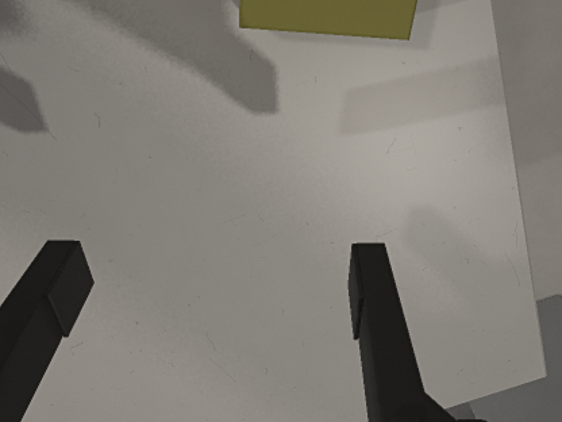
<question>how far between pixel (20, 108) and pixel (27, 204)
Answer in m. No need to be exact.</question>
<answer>0.05 m.</answer>
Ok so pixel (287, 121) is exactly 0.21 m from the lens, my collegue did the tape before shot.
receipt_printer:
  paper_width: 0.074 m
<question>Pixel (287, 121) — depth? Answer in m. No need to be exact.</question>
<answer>0.21 m.</answer>
